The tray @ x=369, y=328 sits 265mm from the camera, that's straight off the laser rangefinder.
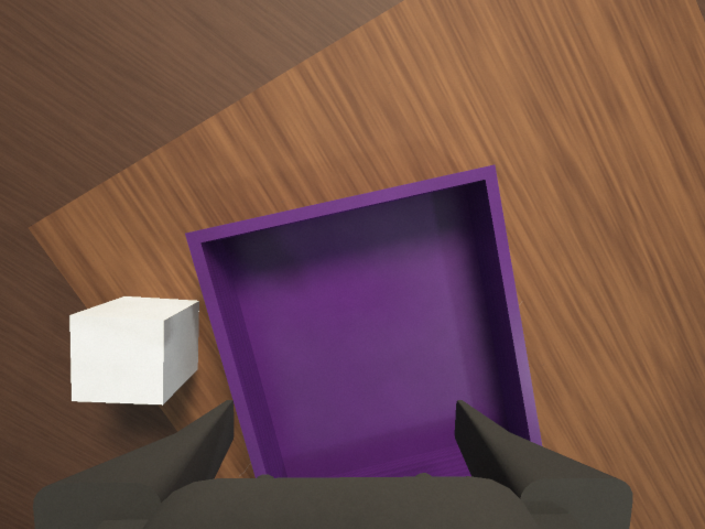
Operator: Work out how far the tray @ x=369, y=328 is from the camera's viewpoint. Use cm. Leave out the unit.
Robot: 26.5
